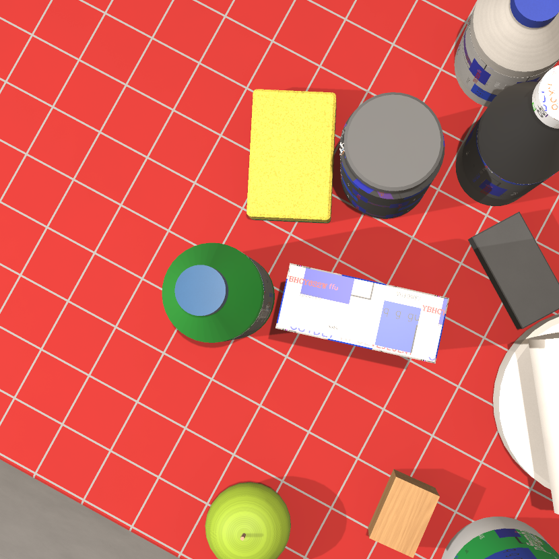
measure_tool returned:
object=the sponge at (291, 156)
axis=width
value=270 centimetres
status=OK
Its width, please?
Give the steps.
270 centimetres can't be right, so I'll go by the picture.
Depth ≈ 67.8 cm
Edge pixels: (250, 154), (333, 158)
Apparent size = √((333 − 250)² + (158 − 154)²) = 83 px
Focal length ≈ 930 px
Real size = depth × apparent size / focal length = 67.8 × 83 / 930 = 6.1 cm
